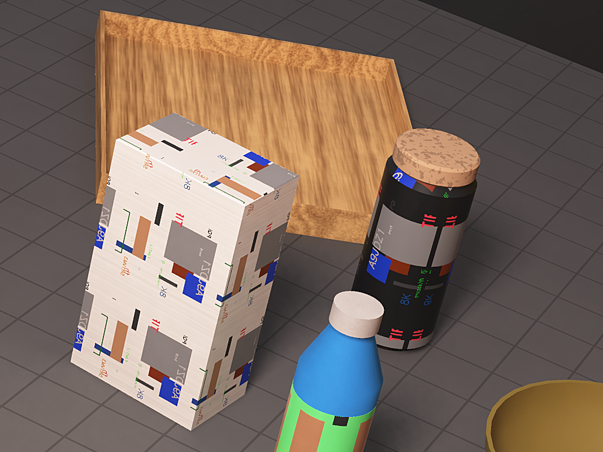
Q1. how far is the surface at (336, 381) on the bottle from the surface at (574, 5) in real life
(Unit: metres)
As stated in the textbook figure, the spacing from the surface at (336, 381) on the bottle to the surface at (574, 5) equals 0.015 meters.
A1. I think there's been a mix-up: it looks like 3.57 meters, not 0.015 meters.

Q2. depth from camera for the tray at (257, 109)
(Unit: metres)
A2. 1.82 meters

